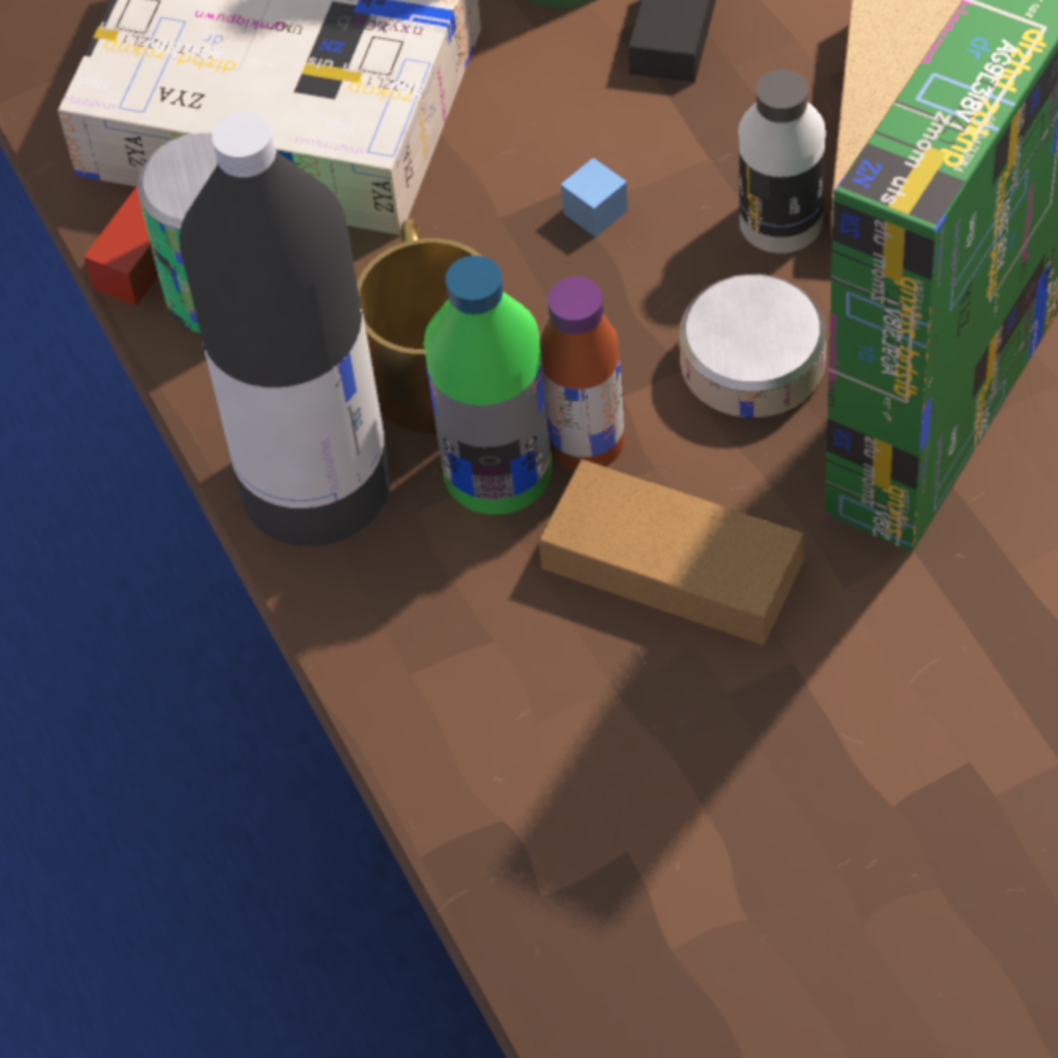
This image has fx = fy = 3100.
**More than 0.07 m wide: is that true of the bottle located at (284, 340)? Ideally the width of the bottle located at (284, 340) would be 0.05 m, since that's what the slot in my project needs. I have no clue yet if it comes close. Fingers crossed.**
yes

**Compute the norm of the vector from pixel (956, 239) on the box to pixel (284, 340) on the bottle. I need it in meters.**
0.35 m

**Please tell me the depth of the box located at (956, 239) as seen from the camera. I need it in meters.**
1.55 m

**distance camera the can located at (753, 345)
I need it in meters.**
1.79 m

